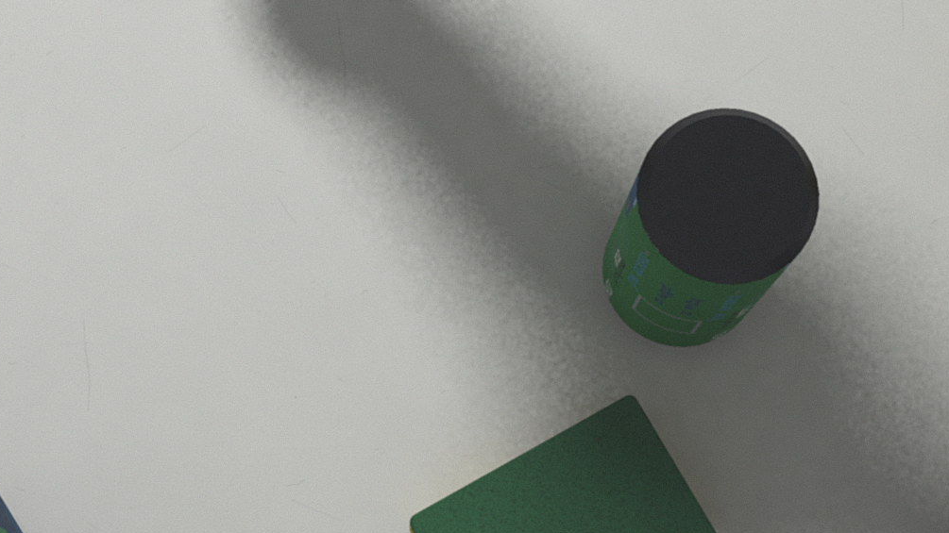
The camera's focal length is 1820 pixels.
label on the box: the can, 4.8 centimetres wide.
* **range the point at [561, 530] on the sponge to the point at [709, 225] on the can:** 11.1 centimetres
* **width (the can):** 4.8 centimetres
